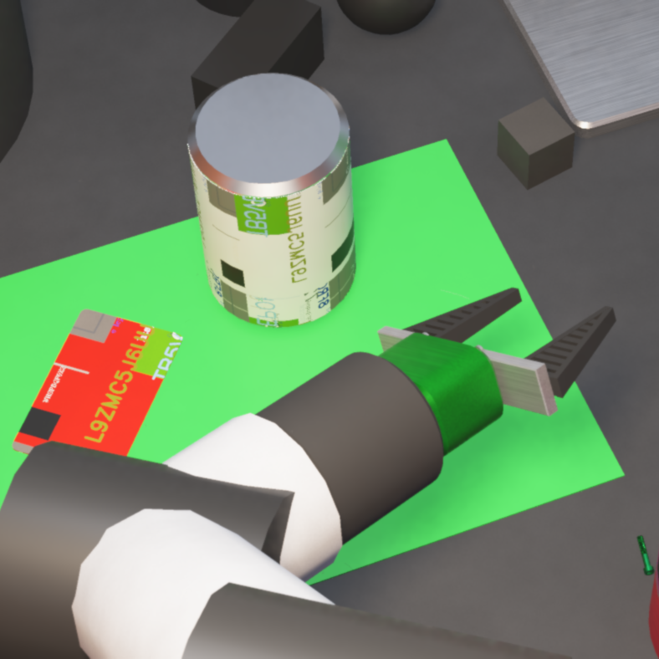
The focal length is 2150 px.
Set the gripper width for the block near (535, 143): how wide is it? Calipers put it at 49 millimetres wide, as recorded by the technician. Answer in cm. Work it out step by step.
Physical span = 4.9 cm (your figure)
There's nothing to calculate: the width is 4.9 cm.
